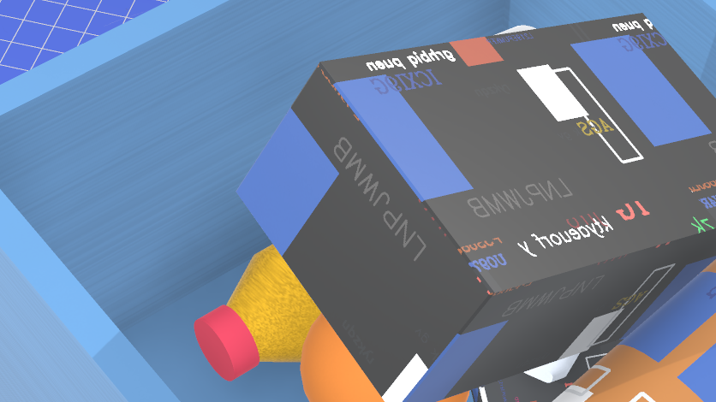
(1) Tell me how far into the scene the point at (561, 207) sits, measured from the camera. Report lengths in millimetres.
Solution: 634
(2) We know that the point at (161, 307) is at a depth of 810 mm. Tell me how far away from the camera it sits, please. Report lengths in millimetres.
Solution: 810
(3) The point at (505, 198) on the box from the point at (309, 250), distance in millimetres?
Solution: 62
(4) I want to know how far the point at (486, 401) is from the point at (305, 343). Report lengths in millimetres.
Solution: 87
